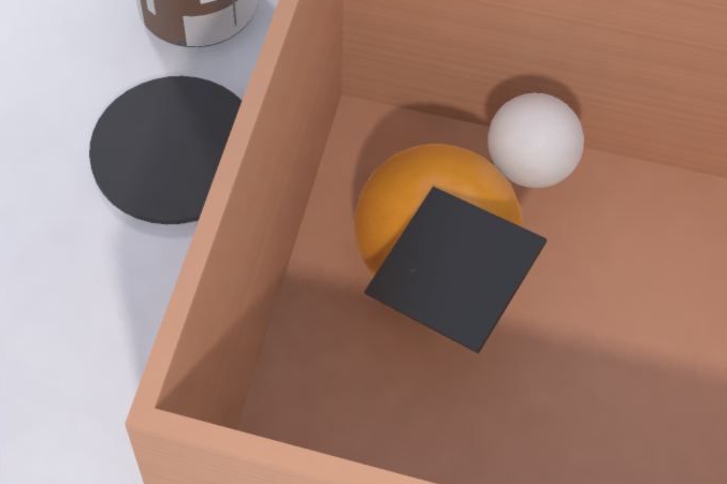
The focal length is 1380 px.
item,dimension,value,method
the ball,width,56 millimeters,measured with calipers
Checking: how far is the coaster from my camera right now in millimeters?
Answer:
The camera is 937 millimeters from the coaster.
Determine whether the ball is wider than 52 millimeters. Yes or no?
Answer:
Yes.
